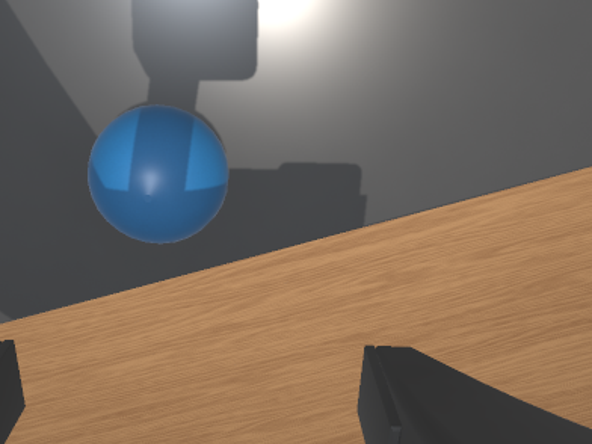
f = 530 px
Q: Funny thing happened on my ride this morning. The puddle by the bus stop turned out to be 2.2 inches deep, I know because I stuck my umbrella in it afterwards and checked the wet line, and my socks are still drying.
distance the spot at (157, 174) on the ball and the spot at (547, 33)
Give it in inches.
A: Roughly 7 inches in a straight line.
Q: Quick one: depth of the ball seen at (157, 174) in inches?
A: Around 7.4 inches.
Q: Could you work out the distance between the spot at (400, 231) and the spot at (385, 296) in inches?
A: Close to 6.1 inches.
